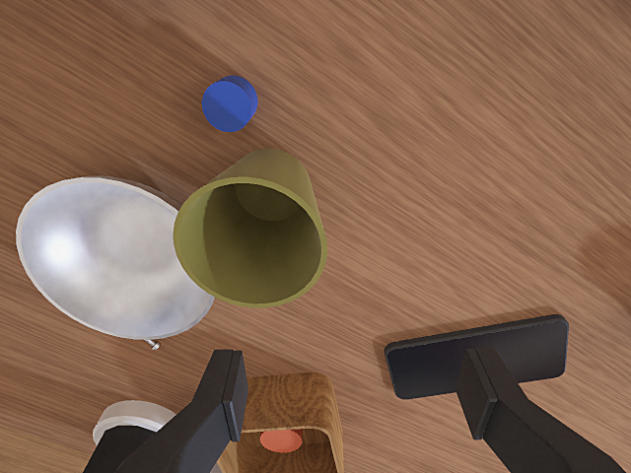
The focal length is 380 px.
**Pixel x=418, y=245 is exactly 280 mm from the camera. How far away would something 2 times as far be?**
That comes to 560 mm.

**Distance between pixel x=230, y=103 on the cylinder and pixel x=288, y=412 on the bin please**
251 mm

